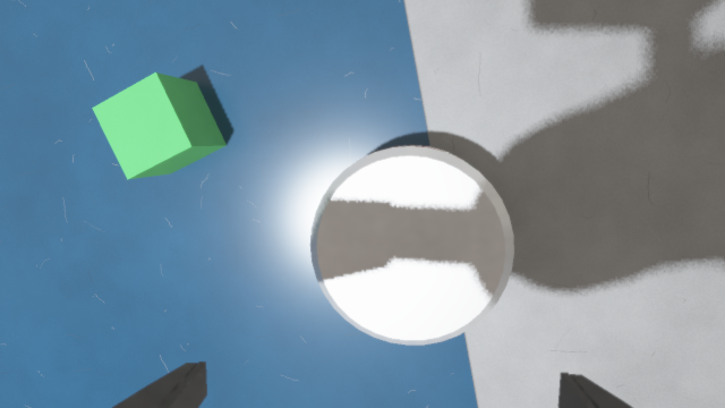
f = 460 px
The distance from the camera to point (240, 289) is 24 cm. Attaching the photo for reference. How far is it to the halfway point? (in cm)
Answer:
12 cm
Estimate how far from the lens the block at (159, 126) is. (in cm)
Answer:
Approximately 19.8 cm
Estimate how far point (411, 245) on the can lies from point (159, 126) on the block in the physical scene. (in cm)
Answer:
Approximately 11.8 cm
